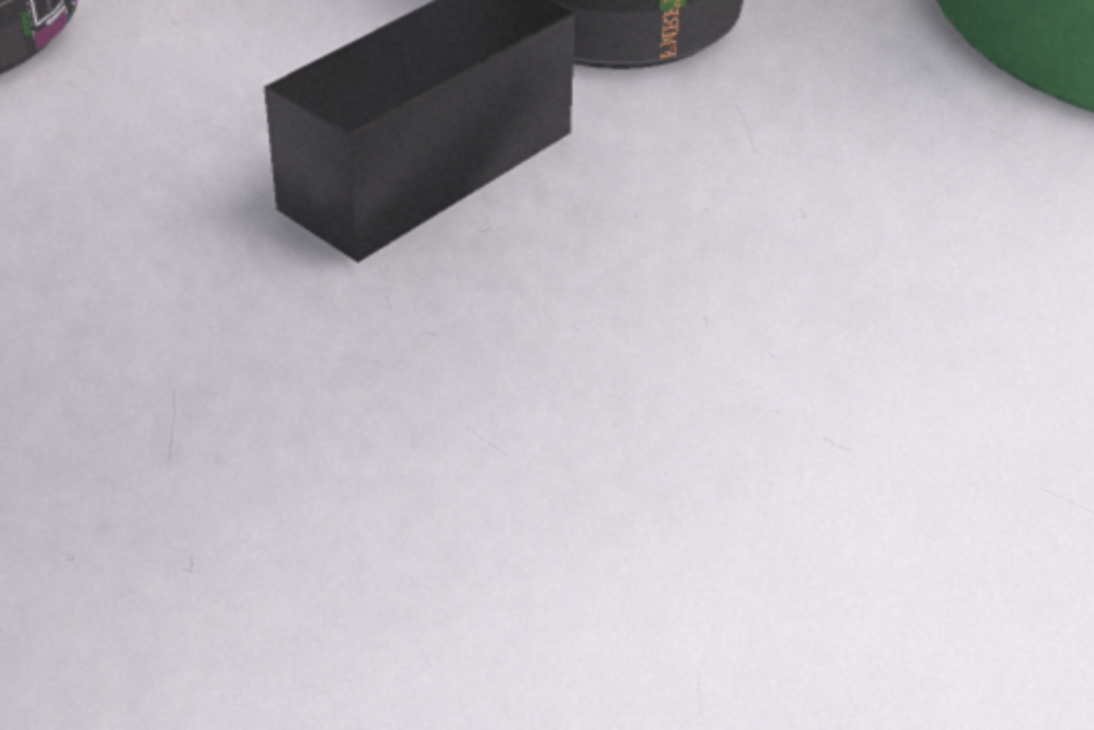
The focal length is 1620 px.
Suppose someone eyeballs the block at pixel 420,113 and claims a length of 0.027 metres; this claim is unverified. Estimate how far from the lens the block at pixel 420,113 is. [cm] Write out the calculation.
Real size ≈ 8.3 cm
Endpoints: (275, 192), (572, 39)
Apparent size = √((572 - 275)² + (192 - 39)²) = 334 px
Depth = focal length · real size / apparent size = 1620 · 8.3 / 334 = 40.3 cm
